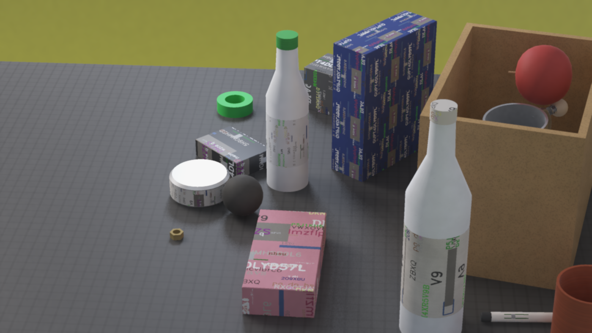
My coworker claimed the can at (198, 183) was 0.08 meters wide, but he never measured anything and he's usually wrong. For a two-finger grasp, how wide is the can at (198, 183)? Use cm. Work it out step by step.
Distance from the camera ~ 186.3 cm
Edges: (169, 183), (225, 183)
Size in pixels = 225 - 169 = 56 px
Focal length ~ 1340 px
Physical size = distance from the camera * size in pixels / focal length = 186.3 * 56 / 1340 = 7.8 cm
